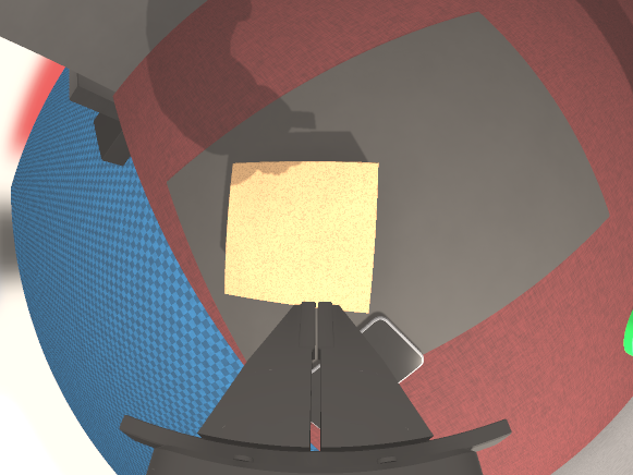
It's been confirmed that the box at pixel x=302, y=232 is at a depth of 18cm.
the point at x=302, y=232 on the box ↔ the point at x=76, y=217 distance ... 227.4cm.
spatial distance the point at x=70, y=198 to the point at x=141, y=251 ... 115.3cm.
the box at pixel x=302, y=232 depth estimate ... 18cm.
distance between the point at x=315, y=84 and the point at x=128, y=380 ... 210cm.
